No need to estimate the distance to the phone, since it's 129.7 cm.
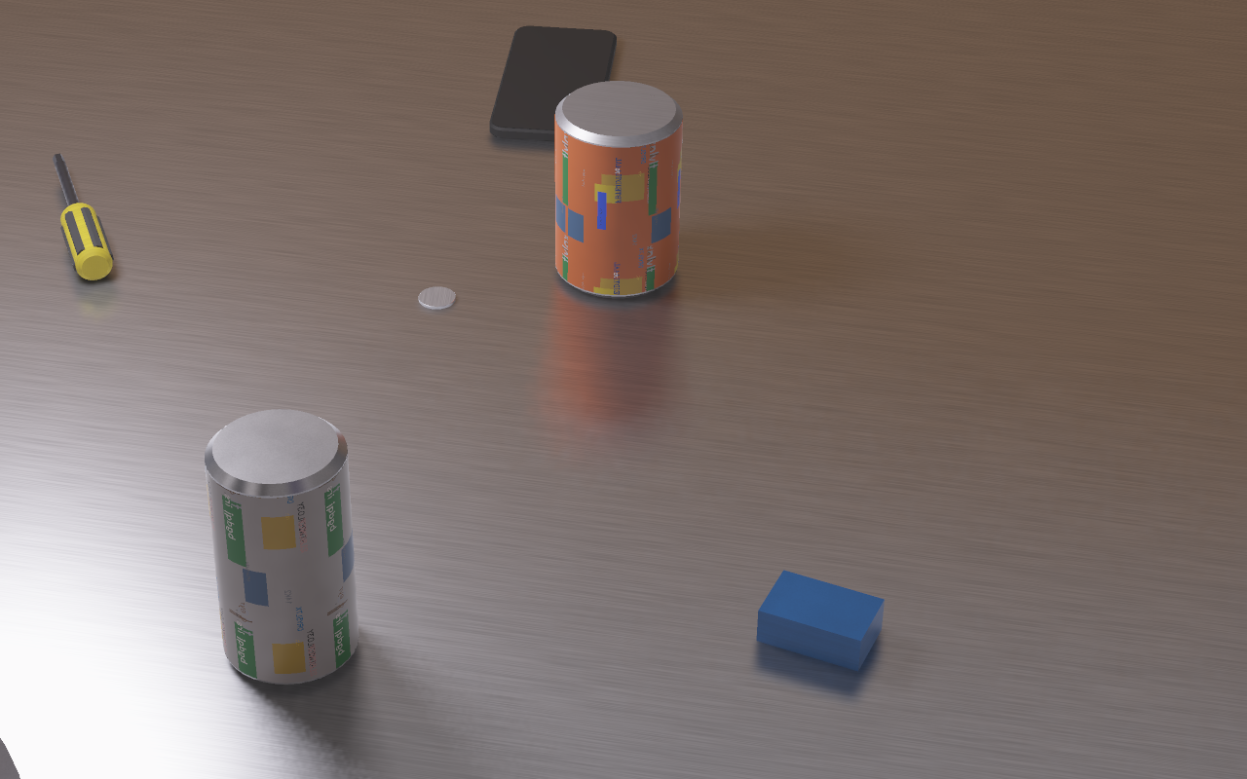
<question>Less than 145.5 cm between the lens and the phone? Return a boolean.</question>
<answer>True</answer>
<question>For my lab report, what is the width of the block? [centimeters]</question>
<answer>3 cm</answer>
